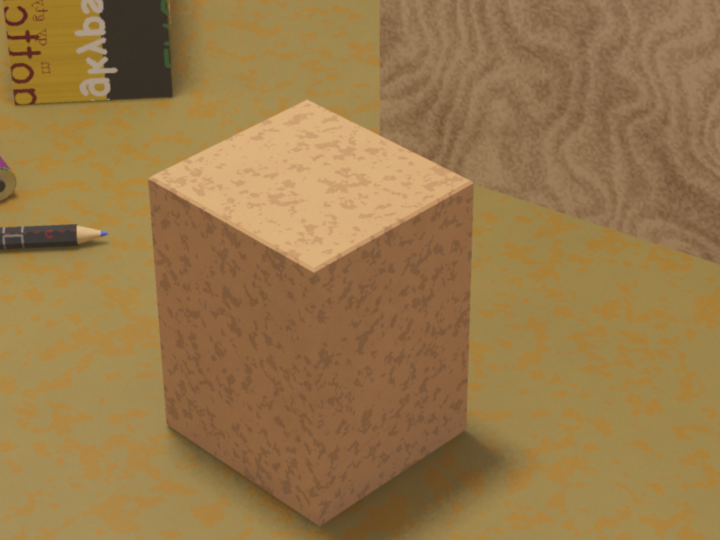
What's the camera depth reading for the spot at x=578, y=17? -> Its depth is about 27.2 inches.
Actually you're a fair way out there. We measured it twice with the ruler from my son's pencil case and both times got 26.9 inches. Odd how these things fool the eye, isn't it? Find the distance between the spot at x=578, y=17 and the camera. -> The depth is 26.9 inches.
